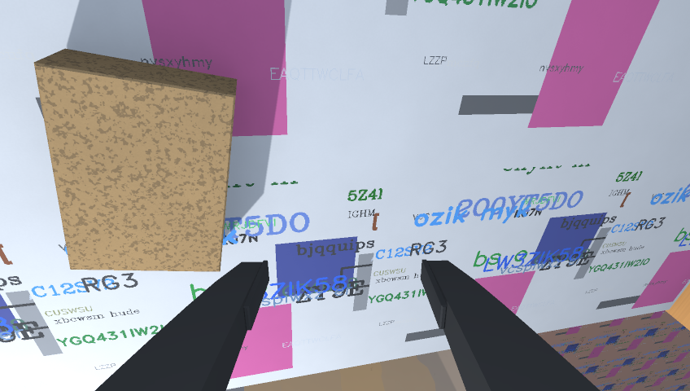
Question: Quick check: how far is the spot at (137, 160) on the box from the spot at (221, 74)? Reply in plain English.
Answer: I'd say 56 mm.

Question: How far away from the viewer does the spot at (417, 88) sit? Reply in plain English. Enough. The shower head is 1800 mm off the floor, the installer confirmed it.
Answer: I'd estimate 200 mm.

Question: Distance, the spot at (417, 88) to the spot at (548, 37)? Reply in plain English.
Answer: Around 80 mm.

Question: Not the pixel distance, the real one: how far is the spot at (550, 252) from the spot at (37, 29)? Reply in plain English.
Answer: Somewhere around 361 mm.

